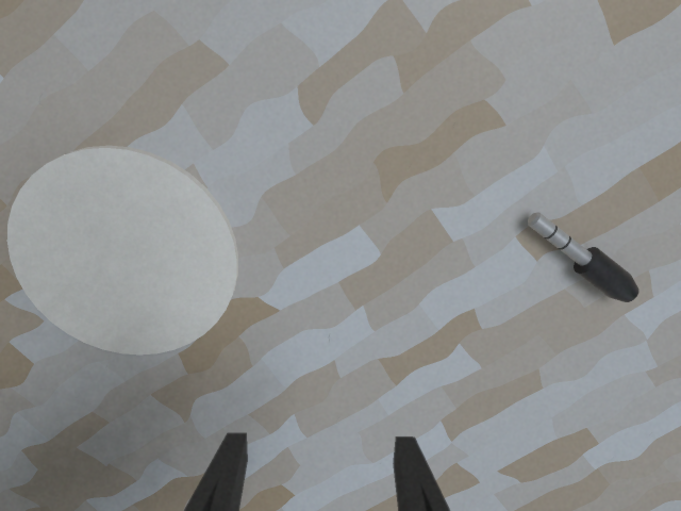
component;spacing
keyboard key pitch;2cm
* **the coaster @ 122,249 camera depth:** 21cm
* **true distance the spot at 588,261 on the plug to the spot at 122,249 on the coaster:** 18cm
